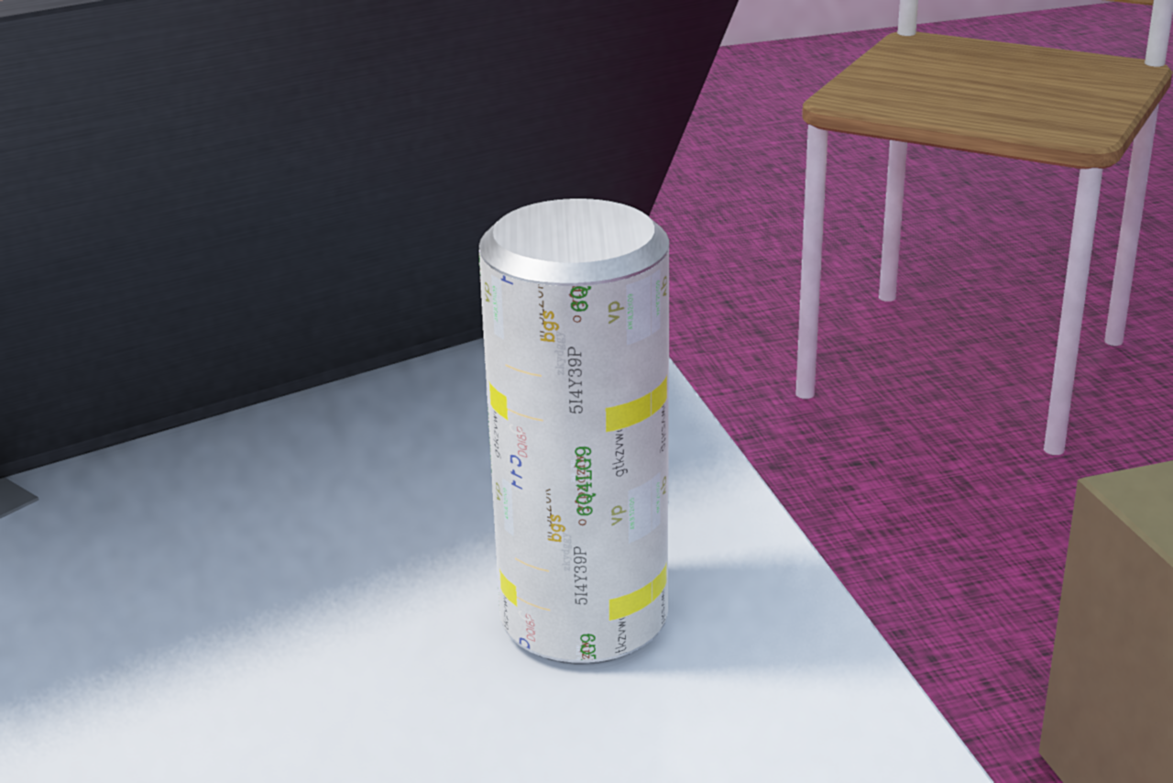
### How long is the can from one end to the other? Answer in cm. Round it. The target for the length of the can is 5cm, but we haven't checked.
Approximately 14cm.

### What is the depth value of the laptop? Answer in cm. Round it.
Approximately 55cm.

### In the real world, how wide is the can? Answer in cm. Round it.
Approximately 5cm.

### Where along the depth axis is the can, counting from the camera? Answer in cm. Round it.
Approximately 46cm.

